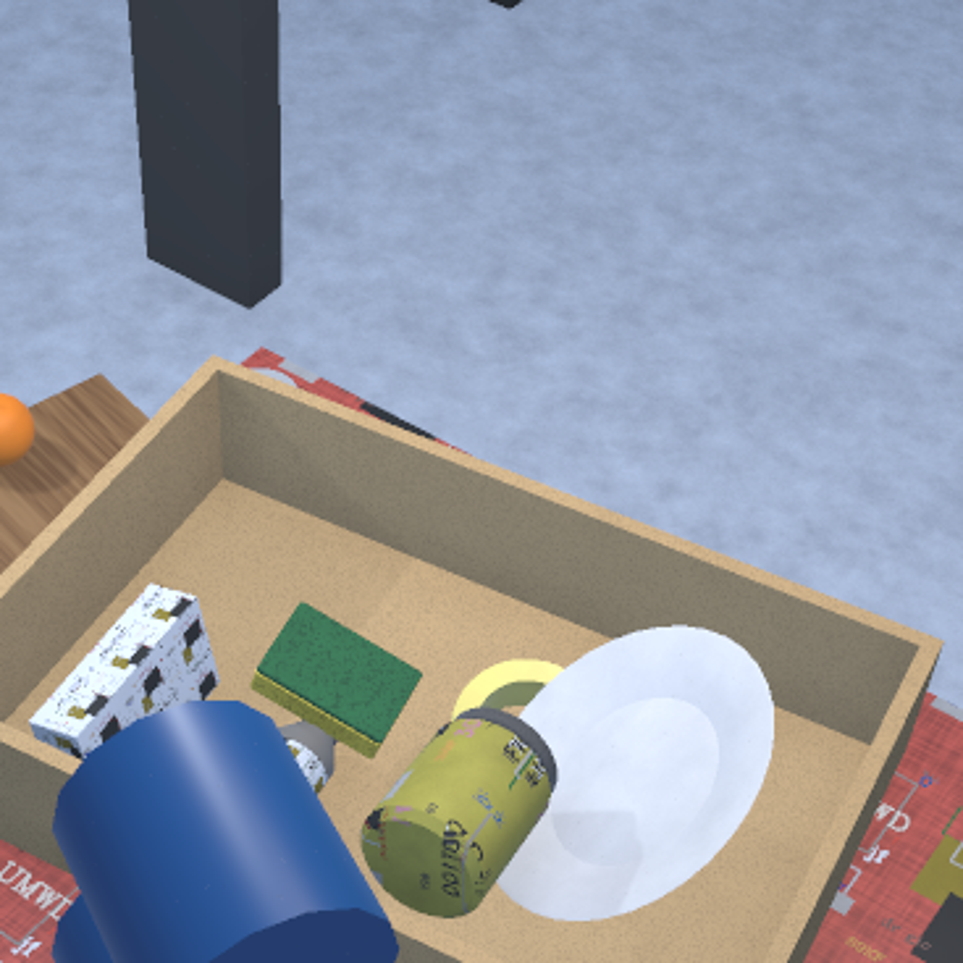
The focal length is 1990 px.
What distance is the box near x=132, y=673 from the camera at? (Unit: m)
1.38 meters

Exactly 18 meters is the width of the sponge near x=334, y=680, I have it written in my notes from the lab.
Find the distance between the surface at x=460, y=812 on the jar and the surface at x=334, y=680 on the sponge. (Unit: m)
0.21 meters

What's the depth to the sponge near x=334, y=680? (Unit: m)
1.4 meters

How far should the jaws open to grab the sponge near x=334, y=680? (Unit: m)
About 0.1 meters, going by the photo. Is 18 meters a typo?

